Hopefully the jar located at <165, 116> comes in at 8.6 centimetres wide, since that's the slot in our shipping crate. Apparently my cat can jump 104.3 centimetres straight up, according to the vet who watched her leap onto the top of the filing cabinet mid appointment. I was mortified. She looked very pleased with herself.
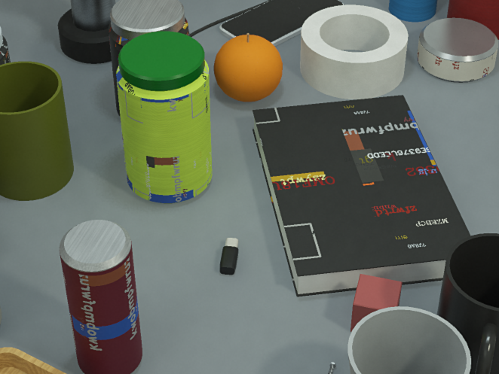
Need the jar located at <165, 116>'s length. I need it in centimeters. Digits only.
16.2

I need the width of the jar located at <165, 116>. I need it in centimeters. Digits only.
8.1

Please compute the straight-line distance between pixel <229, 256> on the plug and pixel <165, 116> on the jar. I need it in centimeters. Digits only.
13.7

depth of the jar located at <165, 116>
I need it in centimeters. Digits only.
88.8

